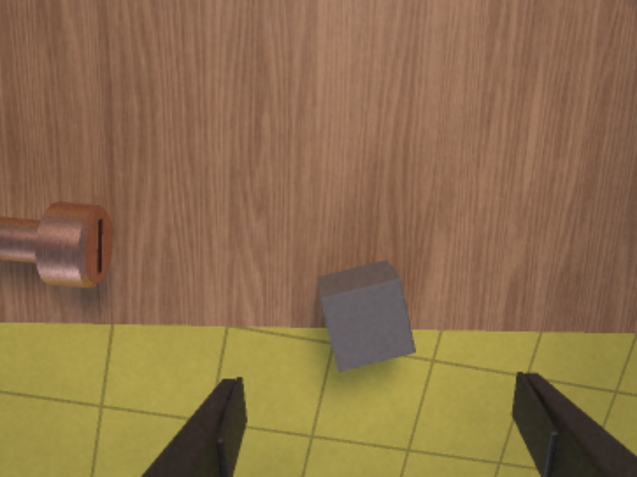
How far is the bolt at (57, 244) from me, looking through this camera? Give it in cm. Approx. 21.7 centimetres
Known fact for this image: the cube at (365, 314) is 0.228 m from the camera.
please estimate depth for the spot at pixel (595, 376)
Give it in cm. Approx. 28.1 centimetres
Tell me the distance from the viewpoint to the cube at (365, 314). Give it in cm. 22.8 centimetres
